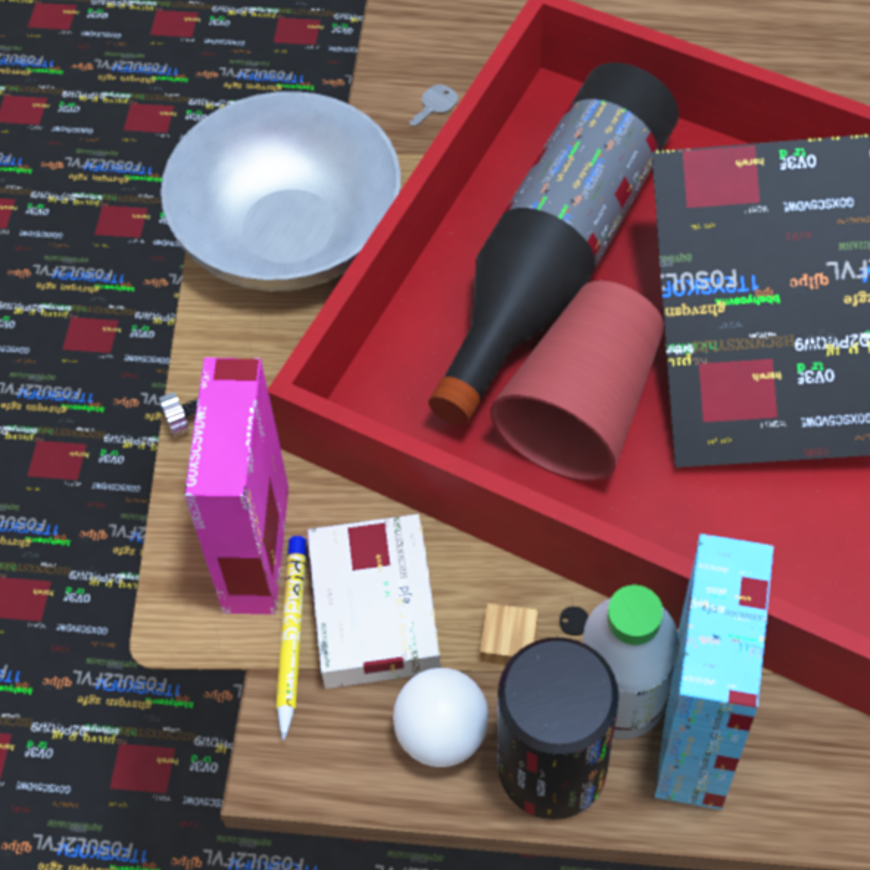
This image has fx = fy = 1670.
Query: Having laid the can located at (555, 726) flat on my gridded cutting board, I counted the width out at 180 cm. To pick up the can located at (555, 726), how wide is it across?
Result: I think there's been a mix-up: it looks like 6.2 cm, not 180 cm.
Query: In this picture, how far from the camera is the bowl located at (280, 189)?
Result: 125.2 cm
